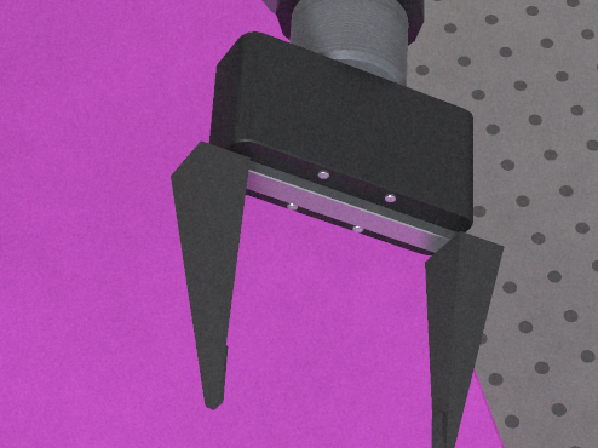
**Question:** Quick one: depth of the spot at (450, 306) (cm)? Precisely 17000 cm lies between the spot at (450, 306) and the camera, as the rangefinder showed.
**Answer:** 17000 cm can't be right. It looks like about 85.3 cm.

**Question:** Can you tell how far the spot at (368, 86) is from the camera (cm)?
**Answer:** 87.8 cm.

